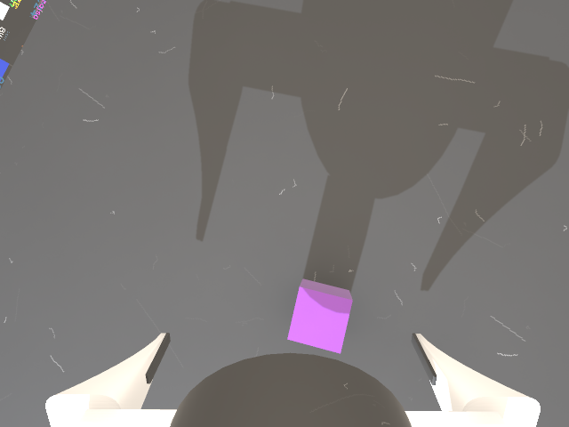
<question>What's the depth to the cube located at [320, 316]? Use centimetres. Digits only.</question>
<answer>15.7</answer>
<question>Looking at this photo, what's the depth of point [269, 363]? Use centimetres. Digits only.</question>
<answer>9.7</answer>
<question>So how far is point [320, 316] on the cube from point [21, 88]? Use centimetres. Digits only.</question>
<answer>20.3</answer>
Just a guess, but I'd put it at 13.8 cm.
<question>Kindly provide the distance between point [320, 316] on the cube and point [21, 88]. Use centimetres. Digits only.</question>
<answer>20.3</answer>
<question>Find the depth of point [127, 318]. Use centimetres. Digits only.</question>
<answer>19.1</answer>
